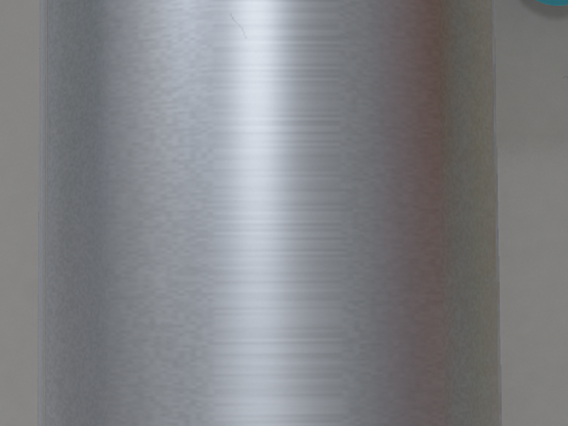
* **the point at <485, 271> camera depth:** 21.7 cm
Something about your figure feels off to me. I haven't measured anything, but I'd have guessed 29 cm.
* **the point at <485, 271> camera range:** 21.7 cm
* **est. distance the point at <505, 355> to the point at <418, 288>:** 42.7 cm
